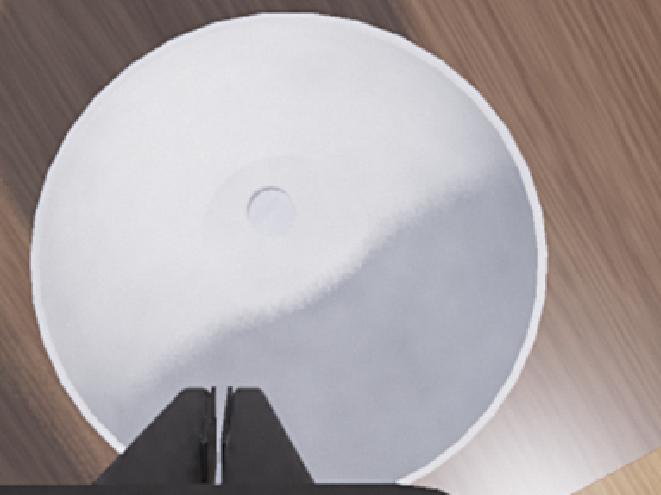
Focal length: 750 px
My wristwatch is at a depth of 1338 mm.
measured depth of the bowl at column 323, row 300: 363 mm
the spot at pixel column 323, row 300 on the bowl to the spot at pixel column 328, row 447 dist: 68 mm
